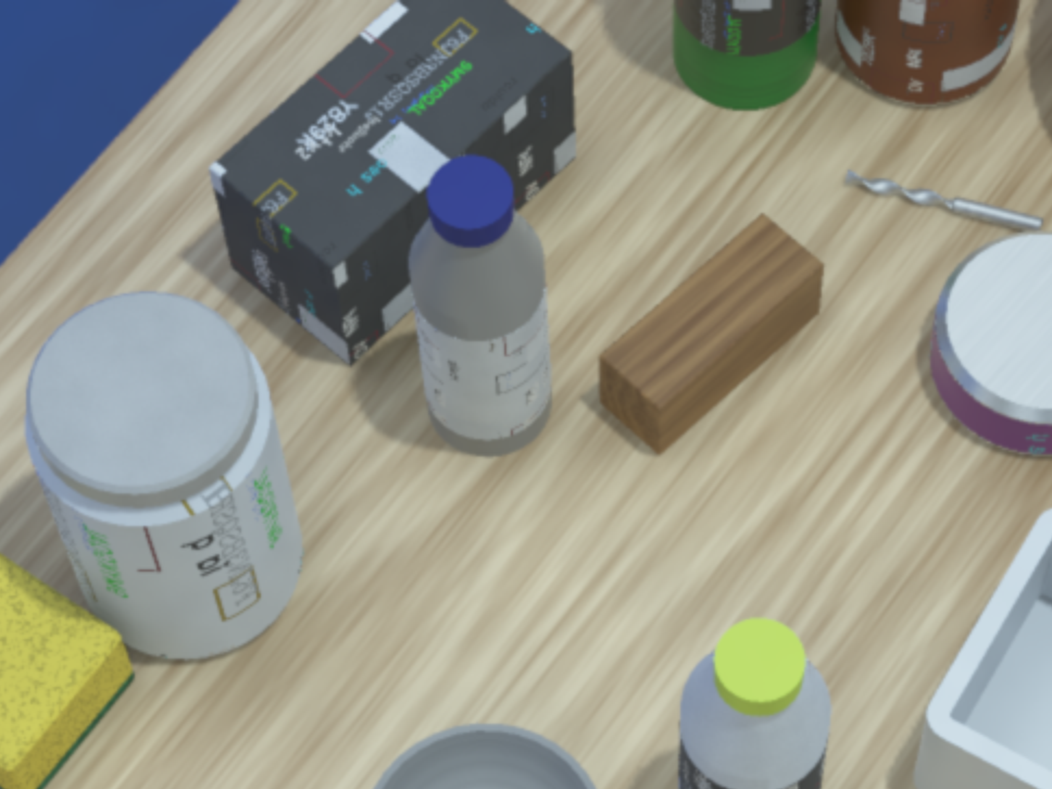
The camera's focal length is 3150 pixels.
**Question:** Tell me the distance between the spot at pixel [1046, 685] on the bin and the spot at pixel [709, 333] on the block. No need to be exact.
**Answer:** Taking depth into account, the spot at pixel [1046, 685] on the bin and the spot at pixel [709, 333] on the block are 7in apart.

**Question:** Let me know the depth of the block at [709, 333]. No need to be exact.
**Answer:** The camera is separated from the block at [709, 333] by 47in.

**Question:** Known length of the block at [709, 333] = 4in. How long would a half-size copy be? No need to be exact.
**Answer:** That would be 2in.

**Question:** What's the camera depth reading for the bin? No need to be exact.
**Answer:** The depth at the bin is 49in.

